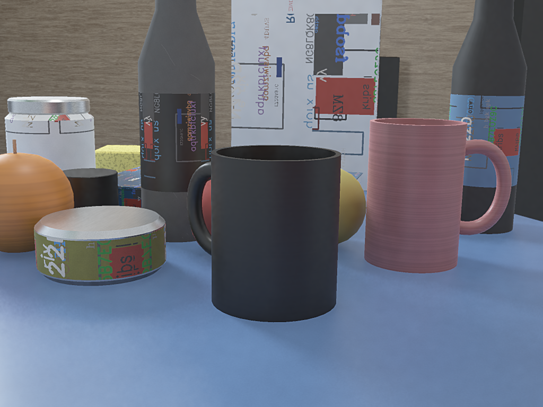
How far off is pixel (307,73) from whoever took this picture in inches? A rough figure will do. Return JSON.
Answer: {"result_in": 29}
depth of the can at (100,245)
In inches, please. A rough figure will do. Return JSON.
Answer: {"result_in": 16}
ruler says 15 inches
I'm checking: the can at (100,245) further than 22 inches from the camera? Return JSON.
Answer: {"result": false}
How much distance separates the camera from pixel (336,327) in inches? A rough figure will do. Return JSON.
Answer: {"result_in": 13}
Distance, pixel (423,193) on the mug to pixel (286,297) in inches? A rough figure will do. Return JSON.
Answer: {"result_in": 5}
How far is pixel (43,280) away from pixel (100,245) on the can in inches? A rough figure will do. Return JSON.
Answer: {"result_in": 2}
